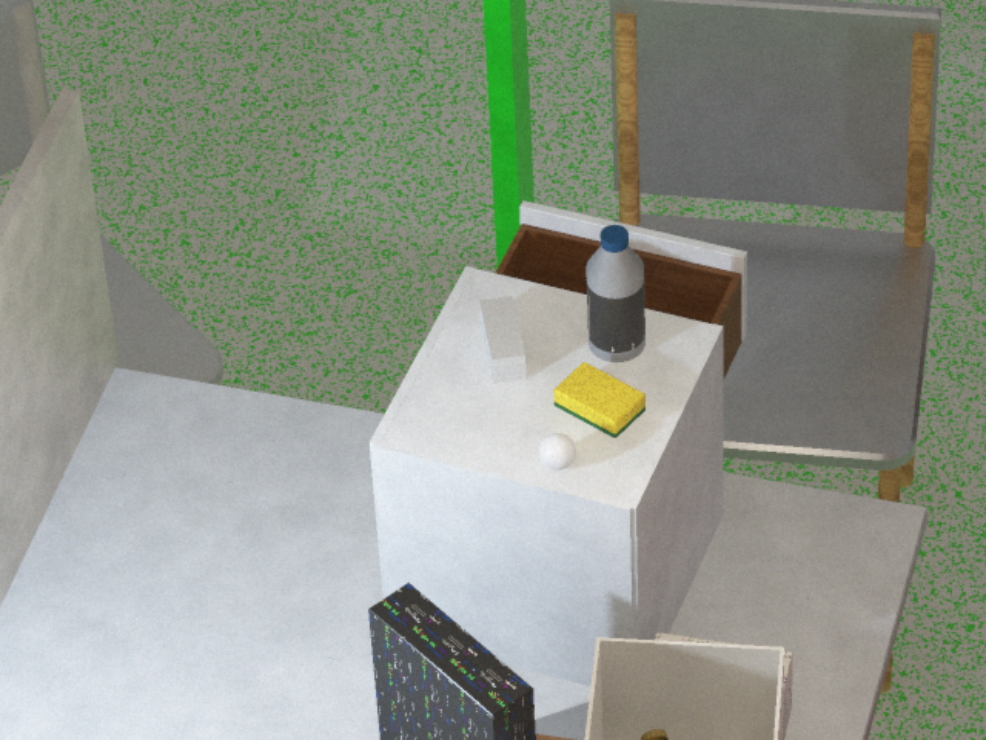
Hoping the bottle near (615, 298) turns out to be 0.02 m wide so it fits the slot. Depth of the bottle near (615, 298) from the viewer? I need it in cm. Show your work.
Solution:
Physical size ≈ 6.0 cm
Endpoints: (587, 293), (643, 293)
Size in pixels = 643 − 587 = 56 px
Focal length ≈ 4080 px
Depth = focal length × physical size / size in pixels = 4080 × 6.0 / 56 = 437.1 cm
